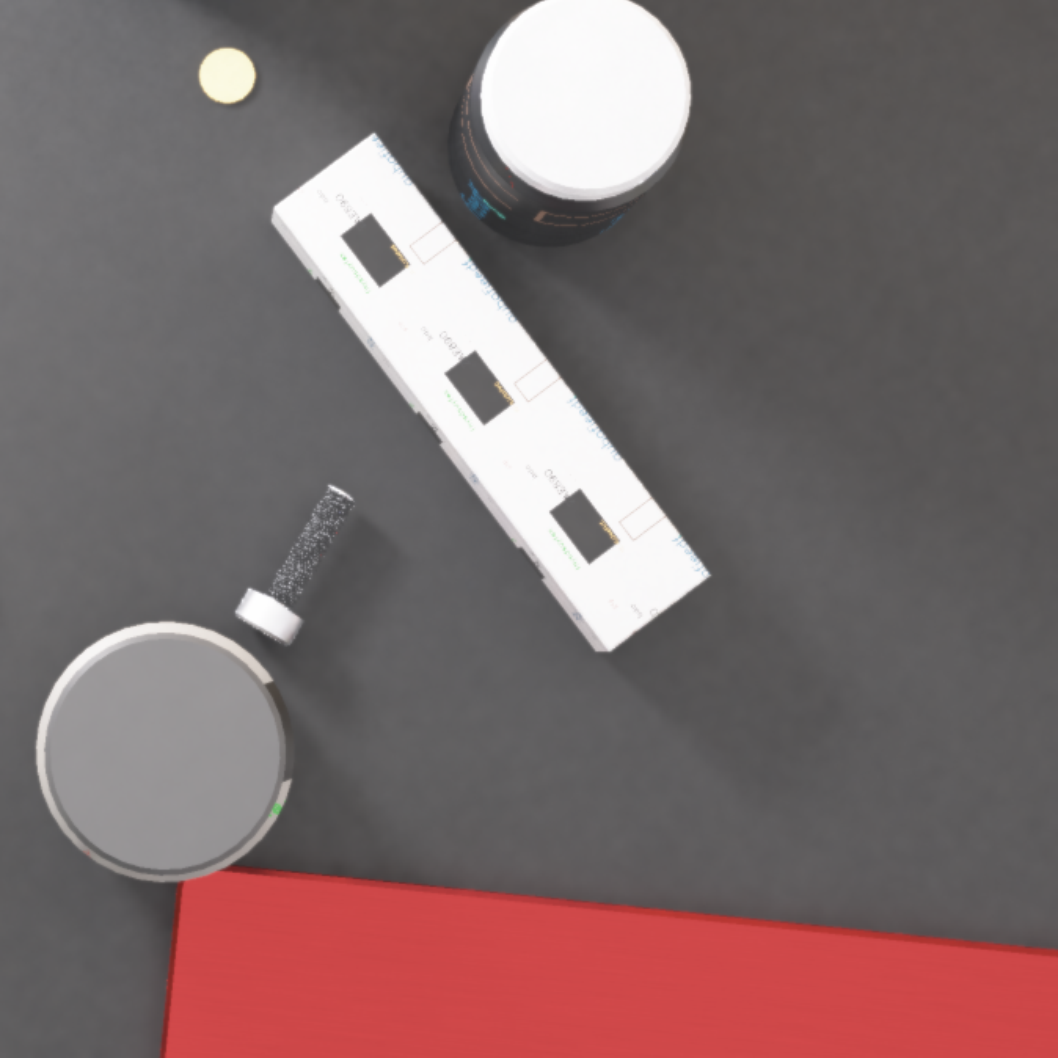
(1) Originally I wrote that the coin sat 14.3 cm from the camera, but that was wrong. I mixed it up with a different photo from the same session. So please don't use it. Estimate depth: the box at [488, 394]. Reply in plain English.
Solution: I'd estimate 110.3 cm.
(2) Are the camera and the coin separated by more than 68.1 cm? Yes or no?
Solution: Yes
